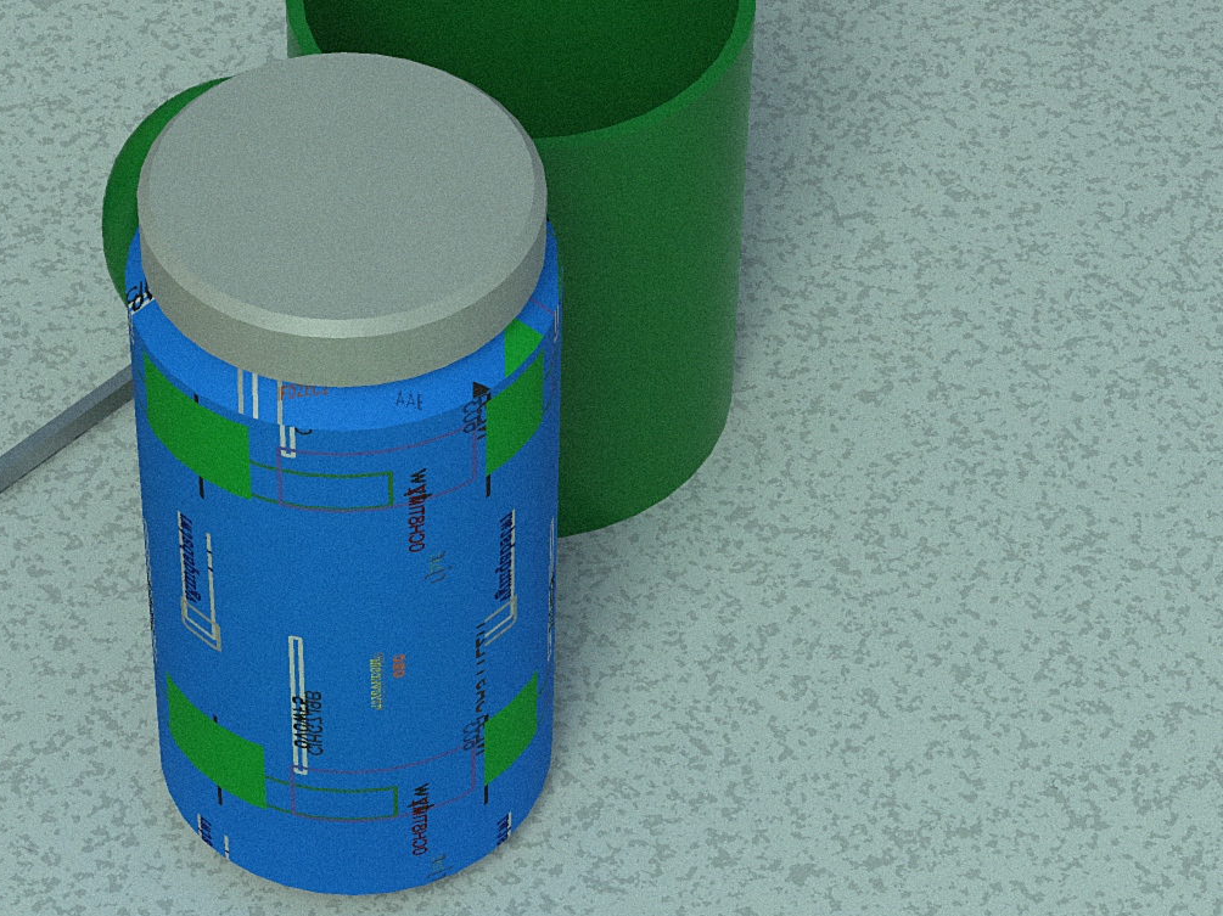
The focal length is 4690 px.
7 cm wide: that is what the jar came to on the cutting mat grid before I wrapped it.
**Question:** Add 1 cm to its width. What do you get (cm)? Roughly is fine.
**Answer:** 8 cm.

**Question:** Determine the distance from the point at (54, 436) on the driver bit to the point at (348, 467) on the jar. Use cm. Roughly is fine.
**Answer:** 17 cm.

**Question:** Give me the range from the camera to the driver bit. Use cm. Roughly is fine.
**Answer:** 91 cm.

